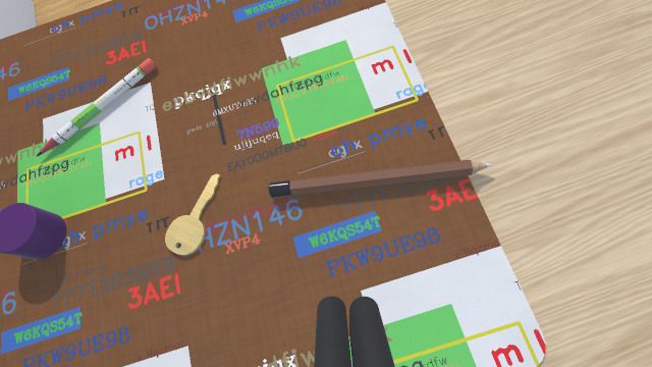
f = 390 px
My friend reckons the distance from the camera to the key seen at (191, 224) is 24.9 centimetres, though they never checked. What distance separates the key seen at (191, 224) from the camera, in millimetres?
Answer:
265 mm.
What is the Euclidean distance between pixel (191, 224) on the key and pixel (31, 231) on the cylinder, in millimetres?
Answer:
100 mm.
